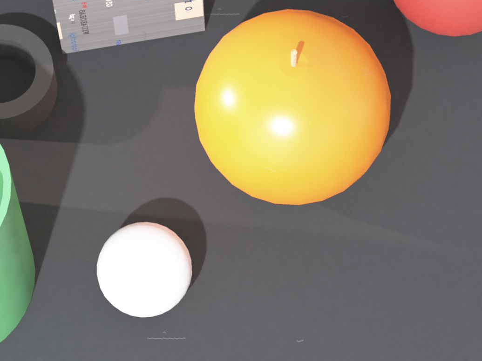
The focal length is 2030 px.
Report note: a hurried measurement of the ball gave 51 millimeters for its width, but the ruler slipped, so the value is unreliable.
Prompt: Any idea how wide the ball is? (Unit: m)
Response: approximately 0.039m

